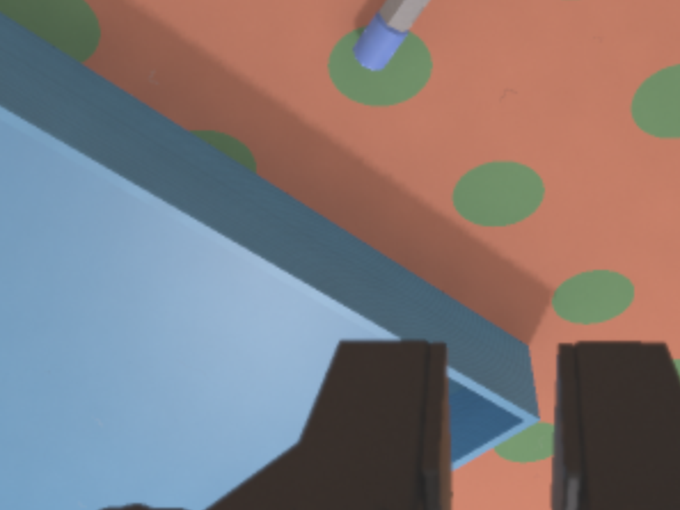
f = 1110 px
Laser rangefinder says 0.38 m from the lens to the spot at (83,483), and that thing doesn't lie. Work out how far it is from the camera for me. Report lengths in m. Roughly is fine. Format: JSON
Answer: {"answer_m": 0.38}
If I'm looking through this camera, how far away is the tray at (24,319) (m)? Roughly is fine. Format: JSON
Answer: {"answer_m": 0.32}
